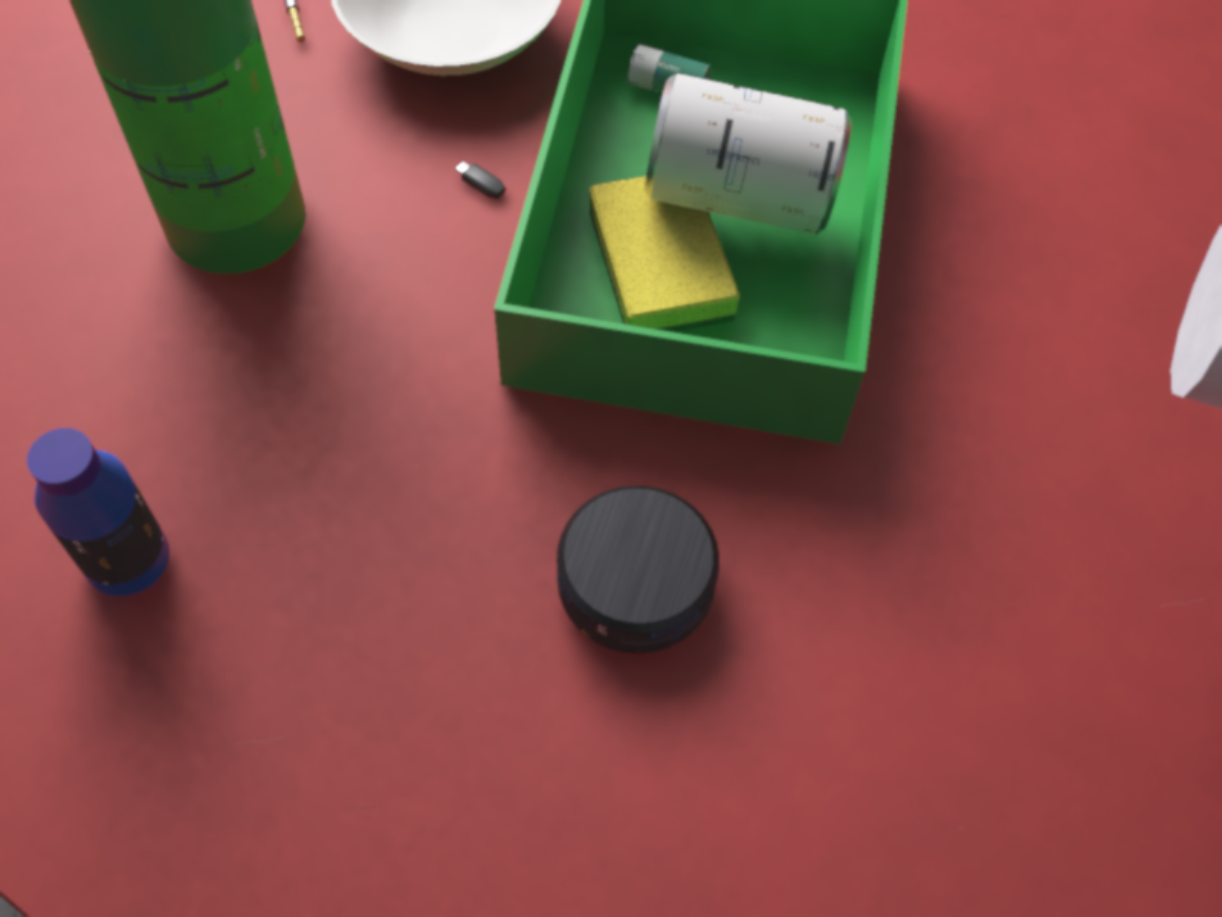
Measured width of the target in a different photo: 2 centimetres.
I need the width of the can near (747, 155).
About 7.2 centimetres across.
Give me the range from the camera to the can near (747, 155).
I'd estimate 76.8 centimetres.
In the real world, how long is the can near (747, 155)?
Maybe 10.8 centimetres.
